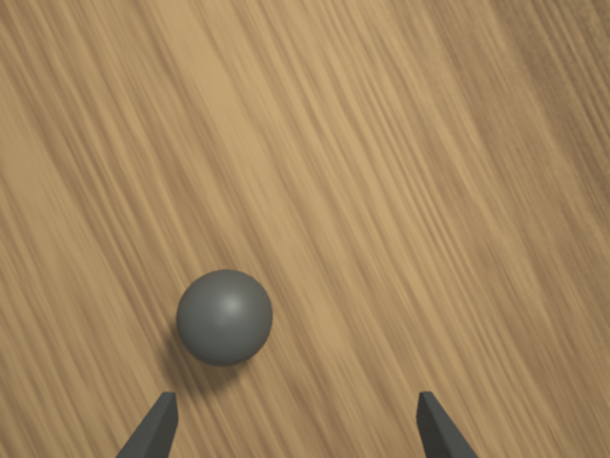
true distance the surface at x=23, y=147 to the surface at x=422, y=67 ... 10.7 inches.
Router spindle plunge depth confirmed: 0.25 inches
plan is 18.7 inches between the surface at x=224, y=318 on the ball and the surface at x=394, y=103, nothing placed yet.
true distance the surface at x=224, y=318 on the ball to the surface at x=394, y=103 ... 7 inches.
